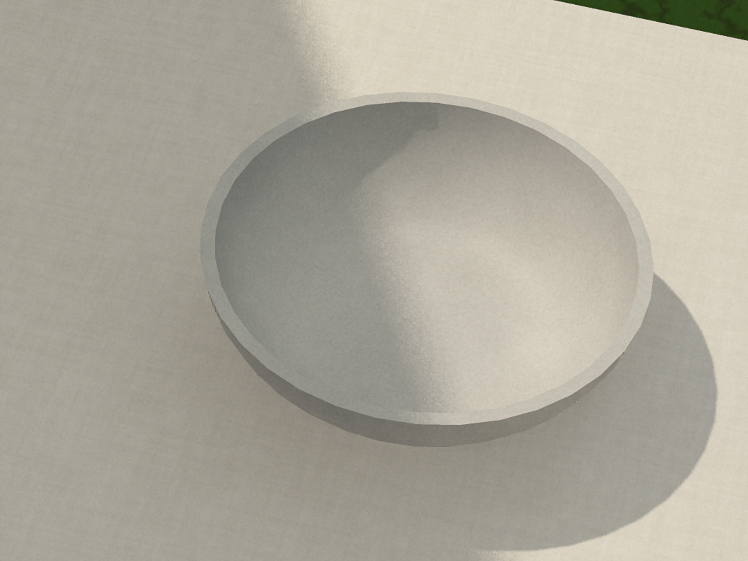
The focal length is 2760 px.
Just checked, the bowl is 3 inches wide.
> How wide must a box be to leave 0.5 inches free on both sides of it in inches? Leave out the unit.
4
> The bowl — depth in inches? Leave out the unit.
19.4
